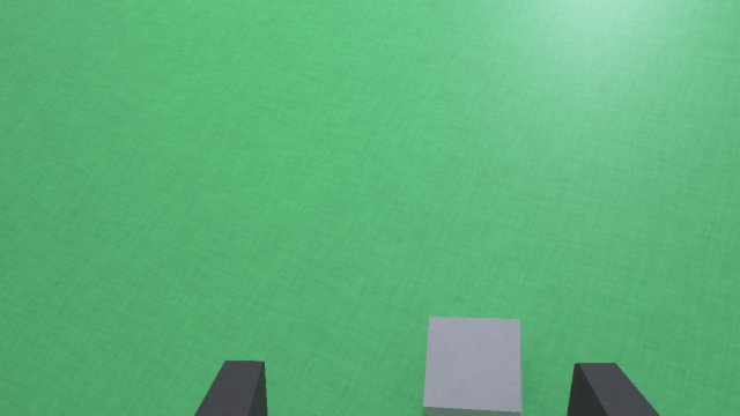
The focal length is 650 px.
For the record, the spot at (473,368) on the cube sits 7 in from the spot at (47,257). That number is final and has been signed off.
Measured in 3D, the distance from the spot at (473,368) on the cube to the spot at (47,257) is 7 in.
